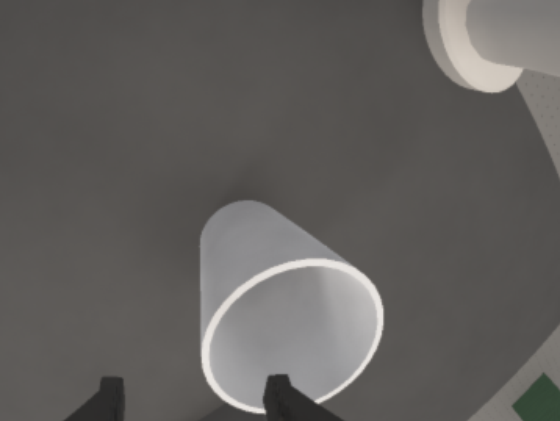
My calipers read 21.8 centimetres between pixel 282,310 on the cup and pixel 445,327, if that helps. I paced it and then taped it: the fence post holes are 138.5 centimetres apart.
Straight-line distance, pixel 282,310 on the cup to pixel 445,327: 21.8 centimetres.
